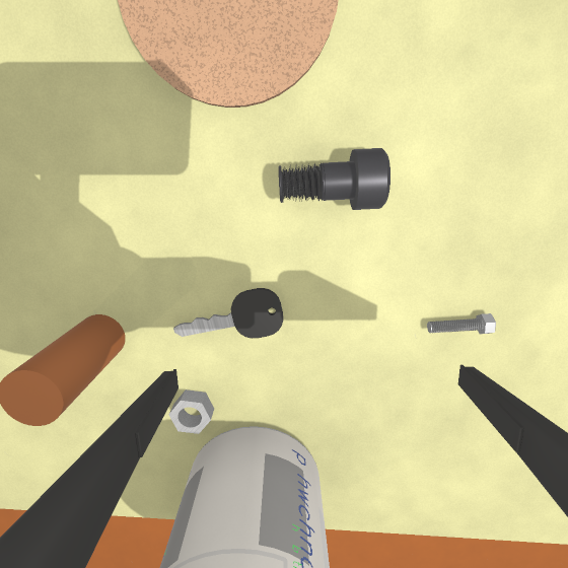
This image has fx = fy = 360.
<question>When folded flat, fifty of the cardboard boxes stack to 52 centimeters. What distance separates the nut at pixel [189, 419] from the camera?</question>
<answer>About 19.9 centimeters.</answer>
